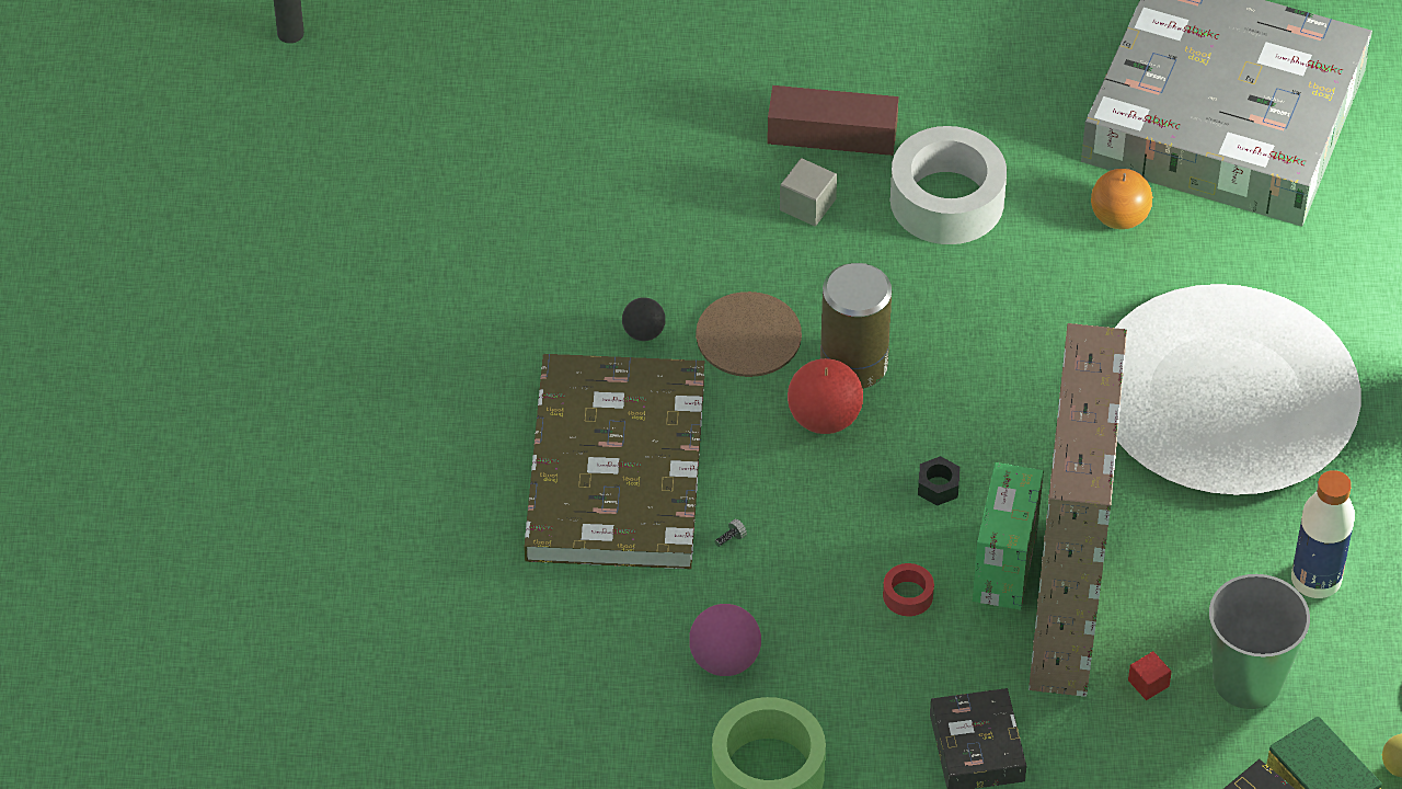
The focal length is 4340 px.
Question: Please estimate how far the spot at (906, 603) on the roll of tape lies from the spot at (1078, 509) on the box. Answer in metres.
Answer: 0.32 m

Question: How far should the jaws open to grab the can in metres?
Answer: 0.06 m

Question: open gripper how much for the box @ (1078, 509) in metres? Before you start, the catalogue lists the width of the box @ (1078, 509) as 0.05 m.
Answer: 0.05 m

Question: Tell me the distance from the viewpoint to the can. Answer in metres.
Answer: 3.95 m

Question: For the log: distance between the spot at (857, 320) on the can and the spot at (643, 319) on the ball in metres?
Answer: 0.22 m

